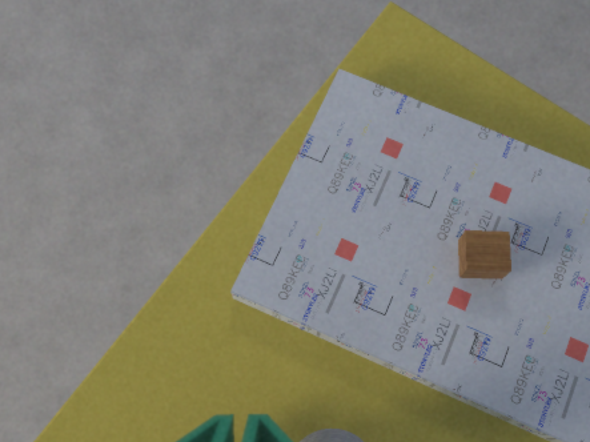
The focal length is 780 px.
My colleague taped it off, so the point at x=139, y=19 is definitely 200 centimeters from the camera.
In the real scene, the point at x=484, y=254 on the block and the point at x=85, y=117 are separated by 148.2 centimeters, point to point.
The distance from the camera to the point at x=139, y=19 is 200 centimeters.
